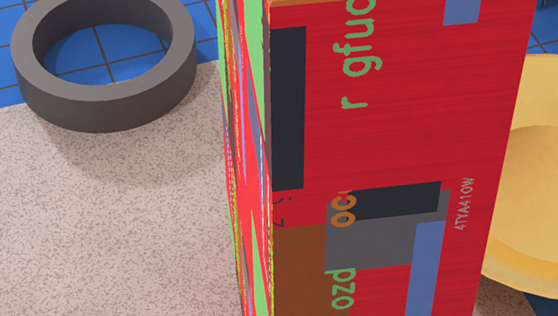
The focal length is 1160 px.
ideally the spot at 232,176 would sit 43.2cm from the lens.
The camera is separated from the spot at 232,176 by 48.3cm.
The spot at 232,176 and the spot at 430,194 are 19.3cm apart.
